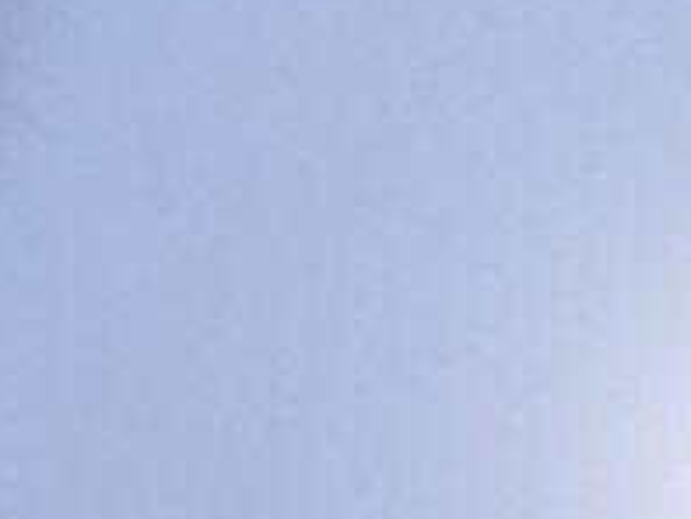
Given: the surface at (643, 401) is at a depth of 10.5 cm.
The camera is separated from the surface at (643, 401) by 10.5 cm.
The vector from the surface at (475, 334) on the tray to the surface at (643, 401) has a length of 1.3 cm.
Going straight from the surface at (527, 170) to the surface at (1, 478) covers 3.8 cm.
